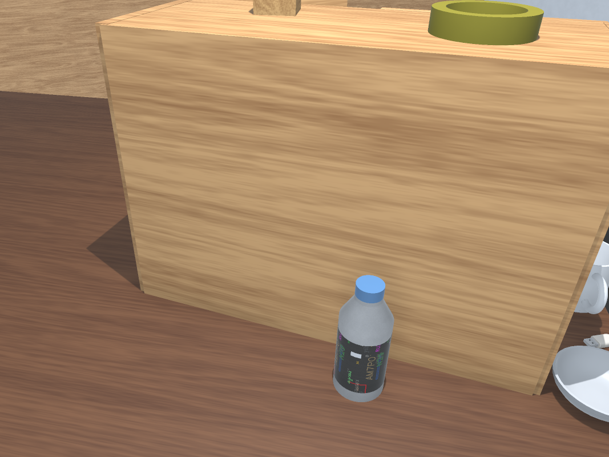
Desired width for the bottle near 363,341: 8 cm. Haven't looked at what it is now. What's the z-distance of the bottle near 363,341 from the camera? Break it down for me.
Actual size: about 5.6 cm
Edges: (336, 335), (390, 341)
Size in pixels = sqrt((390 - 336)^2 + (341 - 335)^2) = 54 px
Focal length: about 510 px
Distance = focal length * actual size / size in pixels = 510 * 5.6 / 54 = 52.9 cm
